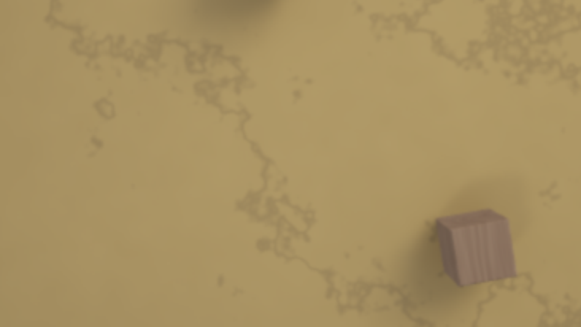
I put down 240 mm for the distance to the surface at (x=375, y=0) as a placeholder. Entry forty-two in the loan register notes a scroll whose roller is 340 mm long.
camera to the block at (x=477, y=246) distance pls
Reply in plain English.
The depth of the block at (x=477, y=246) is 301 mm.
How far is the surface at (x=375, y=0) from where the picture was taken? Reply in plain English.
The range from the camera to the surface at (x=375, y=0) is 315 mm.
